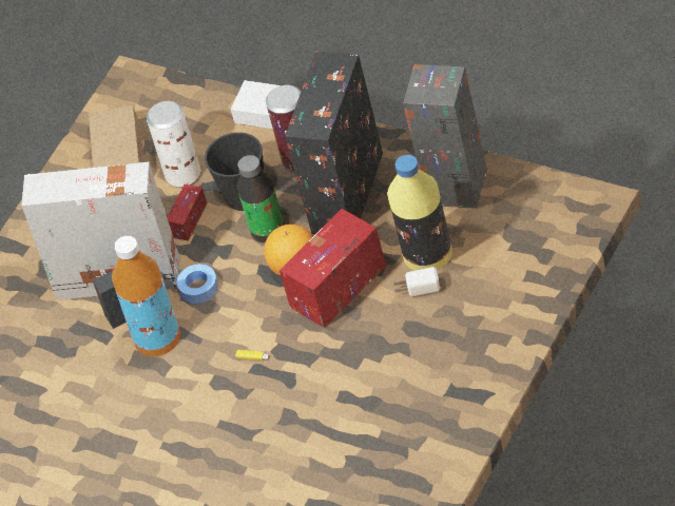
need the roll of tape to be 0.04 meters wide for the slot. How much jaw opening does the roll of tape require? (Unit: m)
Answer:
0.05 meters
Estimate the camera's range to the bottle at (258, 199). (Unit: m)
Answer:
5 meters
